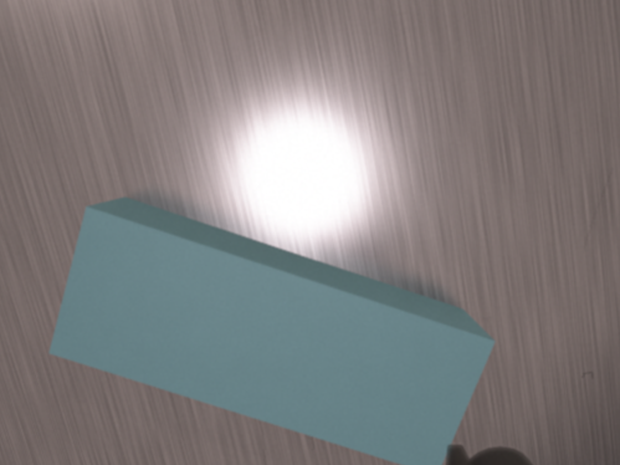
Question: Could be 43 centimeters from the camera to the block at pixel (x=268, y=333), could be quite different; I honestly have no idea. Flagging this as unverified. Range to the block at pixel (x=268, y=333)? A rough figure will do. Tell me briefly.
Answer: The block at pixel (x=268, y=333) is at a depth of 13 centimeters.

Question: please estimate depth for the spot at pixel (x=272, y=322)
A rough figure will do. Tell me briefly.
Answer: The range from the camera to the spot at pixel (x=272, y=322) is 13 centimeters.

